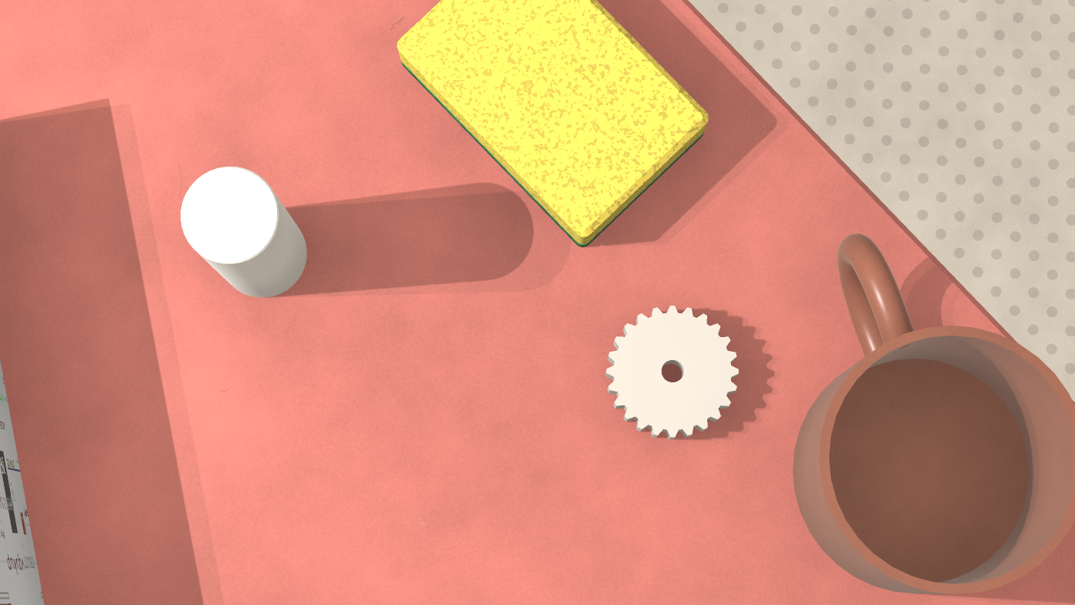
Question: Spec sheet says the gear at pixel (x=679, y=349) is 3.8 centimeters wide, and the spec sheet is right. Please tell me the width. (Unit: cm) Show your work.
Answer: Actual size = 3.8 cm (your figure)
So the width is 3.8 cm.
